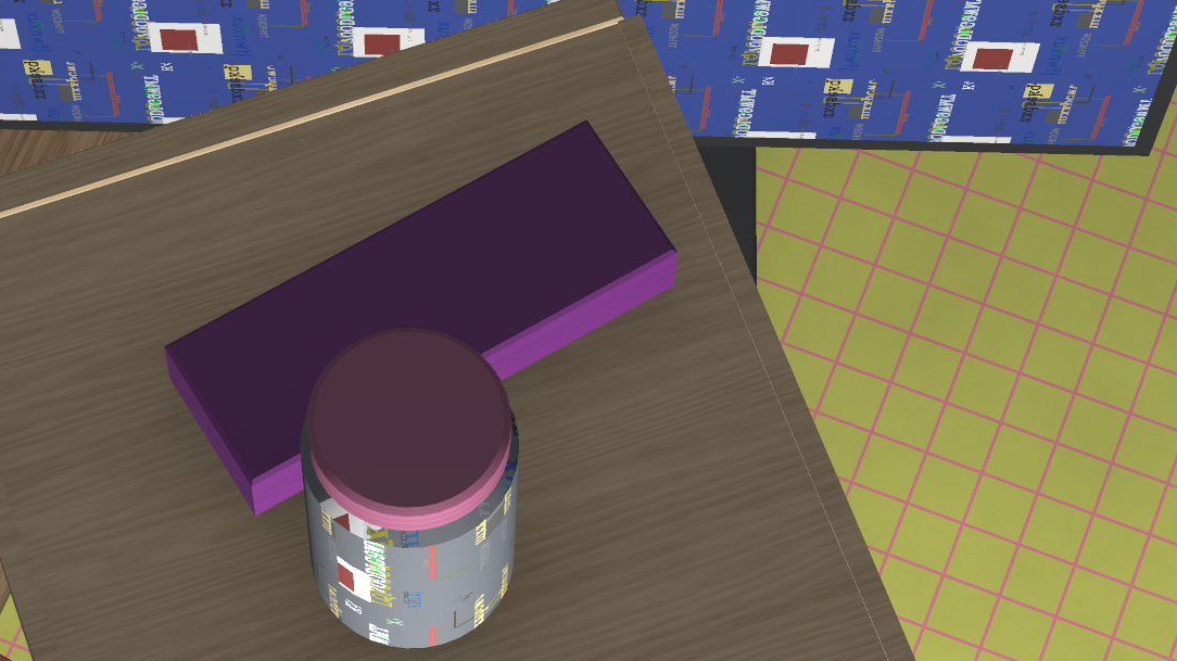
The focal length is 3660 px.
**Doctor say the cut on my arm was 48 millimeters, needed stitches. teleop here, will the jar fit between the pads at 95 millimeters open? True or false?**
true

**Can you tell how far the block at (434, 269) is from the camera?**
Somewhere near 1141 millimeters.

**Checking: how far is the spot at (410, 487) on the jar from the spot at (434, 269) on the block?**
The distance is about 137 millimeters.

